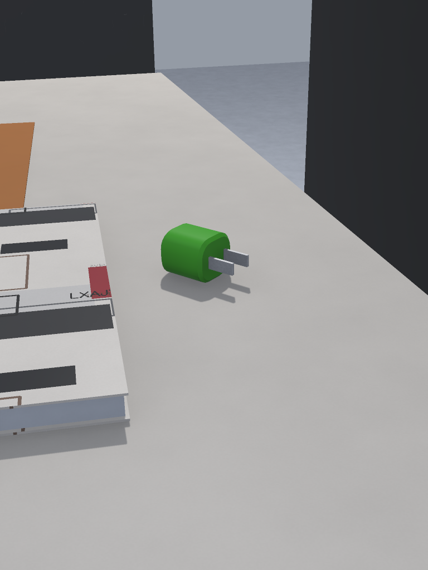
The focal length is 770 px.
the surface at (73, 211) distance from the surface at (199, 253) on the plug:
10.8 cm
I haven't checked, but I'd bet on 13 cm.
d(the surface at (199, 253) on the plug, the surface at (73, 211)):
10.8 cm
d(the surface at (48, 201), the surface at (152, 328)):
19.6 cm
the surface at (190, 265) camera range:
38.1 cm
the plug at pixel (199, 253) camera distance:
37.6 cm
